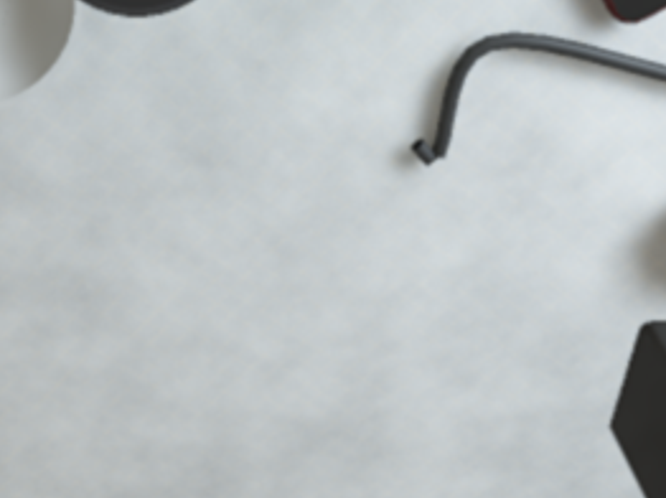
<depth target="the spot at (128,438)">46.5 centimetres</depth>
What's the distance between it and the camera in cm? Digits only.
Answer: 46.5
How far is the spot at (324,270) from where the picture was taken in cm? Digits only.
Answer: 43
